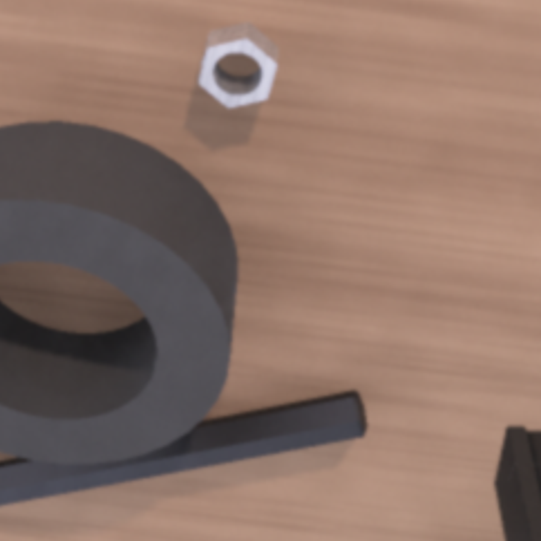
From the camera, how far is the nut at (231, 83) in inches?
about 5.7 in

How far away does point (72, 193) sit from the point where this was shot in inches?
about 5.5 in

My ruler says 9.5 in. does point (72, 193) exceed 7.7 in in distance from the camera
yes

